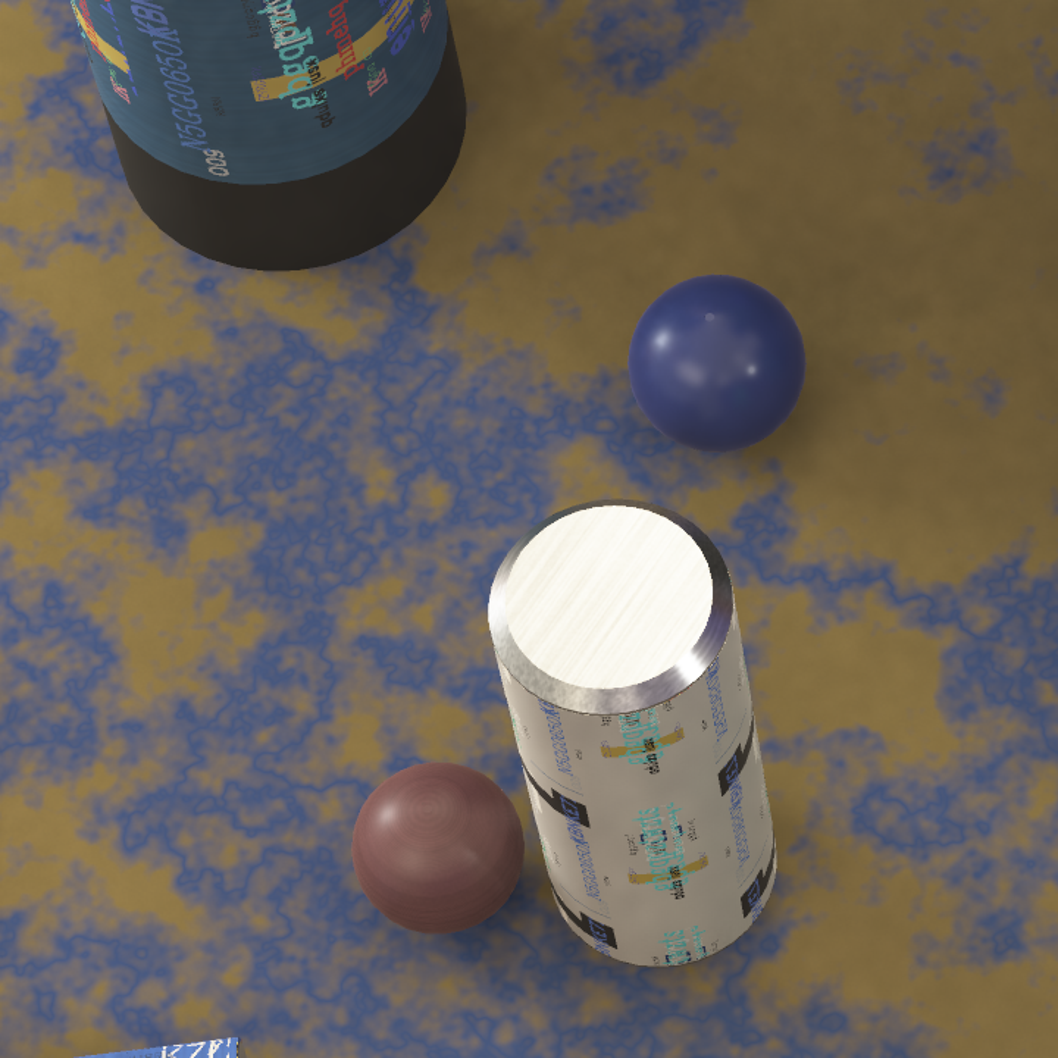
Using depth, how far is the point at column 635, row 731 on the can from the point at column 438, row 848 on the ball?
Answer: roughly 0.1 m
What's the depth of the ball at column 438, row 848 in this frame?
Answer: roughly 1.44 m
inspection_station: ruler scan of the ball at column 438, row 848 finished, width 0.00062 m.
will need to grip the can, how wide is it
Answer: roughly 0.05 m
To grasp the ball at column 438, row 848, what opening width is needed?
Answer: I think there's been a mix-up: it looks like 0.04 m, not 0.00062 m.
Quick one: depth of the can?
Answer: roughly 1.36 m
